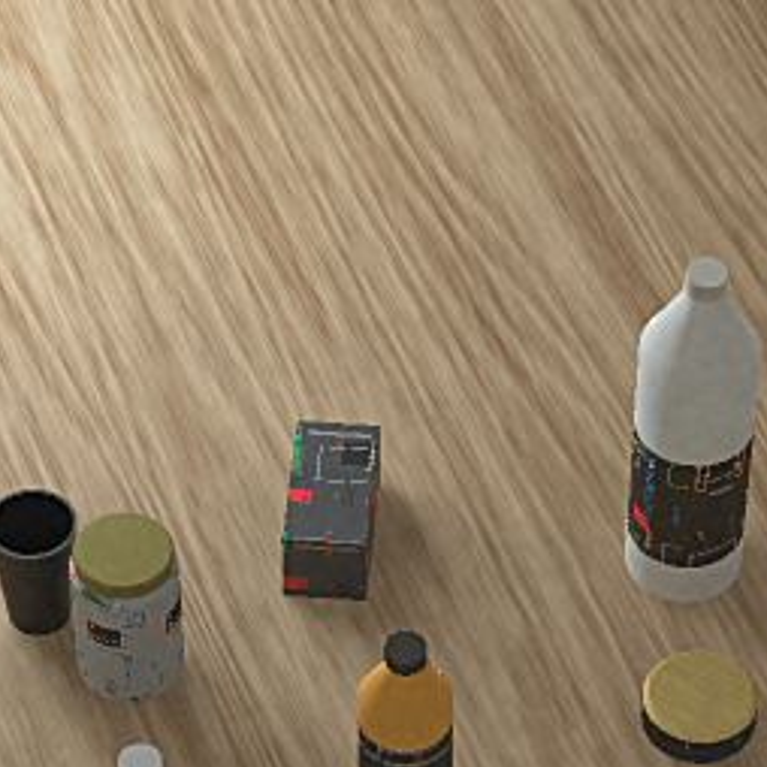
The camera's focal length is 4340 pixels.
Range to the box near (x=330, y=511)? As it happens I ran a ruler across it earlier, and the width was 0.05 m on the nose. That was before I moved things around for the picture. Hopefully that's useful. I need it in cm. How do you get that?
True span = 5.0 cm (as stated)
Edge pixels: (288, 506), (375, 516)
Apparent span = √((375 − 288)² + (516 − 506)²) = 88 px
Distance from the camera = focal length × true span / apparent span = 4340 × 5.0 / 88 = 246.6 cm
